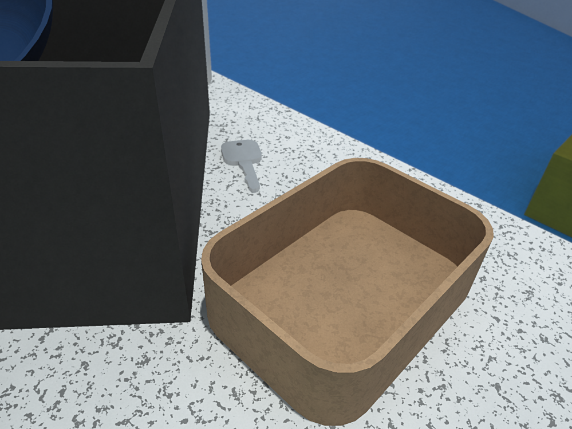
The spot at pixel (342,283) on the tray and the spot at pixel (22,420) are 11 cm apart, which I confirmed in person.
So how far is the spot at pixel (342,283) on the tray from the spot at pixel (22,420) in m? 0.11 m
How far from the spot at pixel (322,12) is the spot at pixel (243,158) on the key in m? 2.423 m
